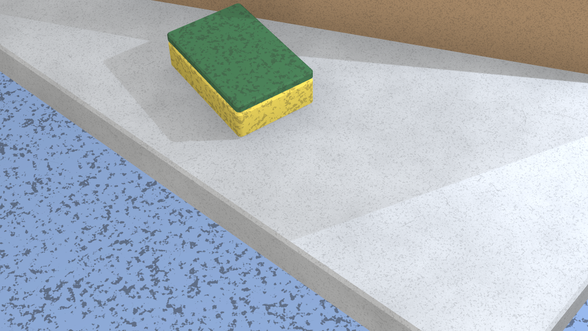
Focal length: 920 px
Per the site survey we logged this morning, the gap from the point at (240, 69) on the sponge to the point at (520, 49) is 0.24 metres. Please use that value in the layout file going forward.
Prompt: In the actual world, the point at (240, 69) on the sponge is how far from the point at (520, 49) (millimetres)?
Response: 240 millimetres

